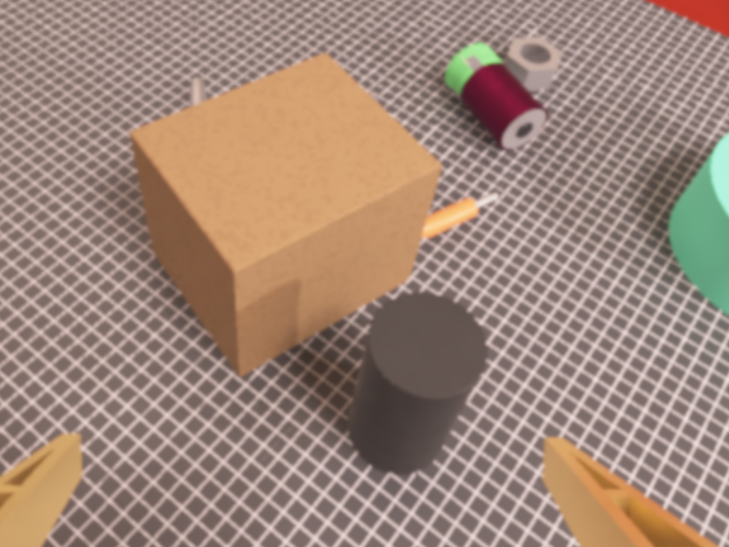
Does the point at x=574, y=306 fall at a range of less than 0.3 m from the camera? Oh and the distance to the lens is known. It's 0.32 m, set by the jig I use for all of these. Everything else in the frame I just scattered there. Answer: No.
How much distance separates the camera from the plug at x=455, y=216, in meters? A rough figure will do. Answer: About 0.33 m.
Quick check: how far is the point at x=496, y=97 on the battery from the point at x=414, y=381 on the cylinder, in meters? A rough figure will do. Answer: About 0.19 m.
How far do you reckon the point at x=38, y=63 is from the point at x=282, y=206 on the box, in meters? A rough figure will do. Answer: About 0.21 m.
